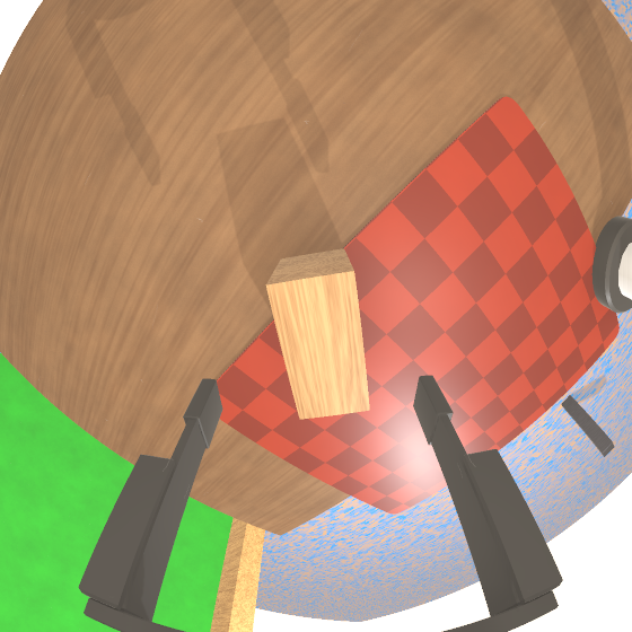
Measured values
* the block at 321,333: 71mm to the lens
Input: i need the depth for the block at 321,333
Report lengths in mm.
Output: 71mm
